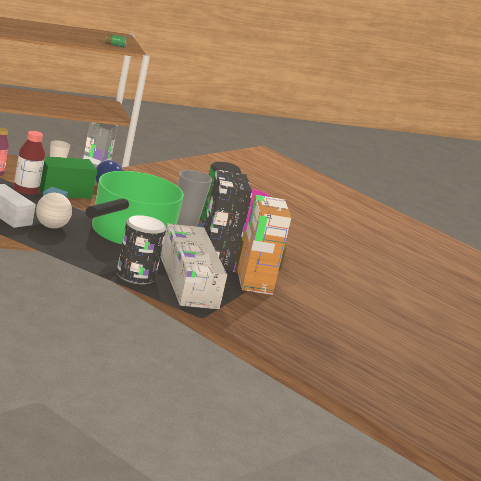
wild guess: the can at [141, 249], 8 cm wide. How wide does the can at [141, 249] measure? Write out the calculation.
Depth ≈ 269.4 cm
Endpoints: (121, 246), (160, 253)
Size in the image = √((160 − 121)² + (253 − 246)²) = 40 px
Focal length ≈ 1470 px
Physical size = depth × size in the image ÷ focal length = 269.4 × 40 ÷ 1470 = 7.3 cm
